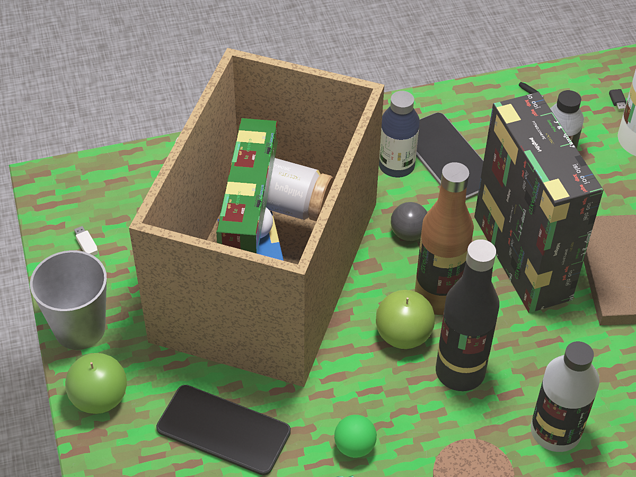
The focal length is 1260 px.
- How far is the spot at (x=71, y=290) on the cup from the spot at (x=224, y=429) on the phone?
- Around 26 centimeters.
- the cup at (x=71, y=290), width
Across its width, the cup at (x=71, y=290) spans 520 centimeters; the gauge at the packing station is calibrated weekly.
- It looks closer to 8 centimeters, so I'd double-check that 520 centimeters.
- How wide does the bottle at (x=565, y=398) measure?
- Around 6 centimeters.
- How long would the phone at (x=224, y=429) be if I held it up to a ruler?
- Around 14 centimeters.
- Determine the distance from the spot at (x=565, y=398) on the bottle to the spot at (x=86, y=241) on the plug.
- Around 64 centimeters.
